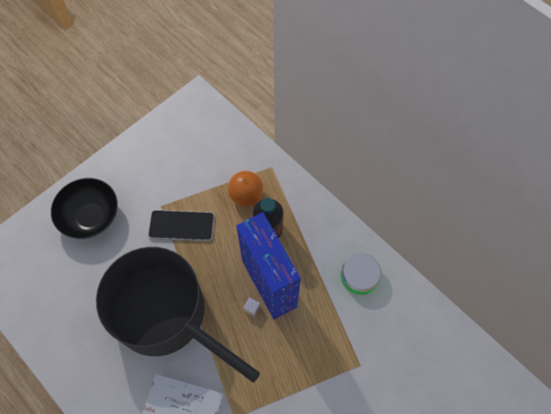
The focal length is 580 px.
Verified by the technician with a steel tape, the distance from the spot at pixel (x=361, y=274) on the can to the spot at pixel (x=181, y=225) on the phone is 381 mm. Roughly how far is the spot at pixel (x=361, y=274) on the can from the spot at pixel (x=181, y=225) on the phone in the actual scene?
381 mm
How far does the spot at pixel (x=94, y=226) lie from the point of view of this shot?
Around 1213 mm
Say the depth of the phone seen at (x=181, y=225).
Around 1208 mm
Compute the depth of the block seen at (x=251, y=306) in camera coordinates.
Around 1121 mm
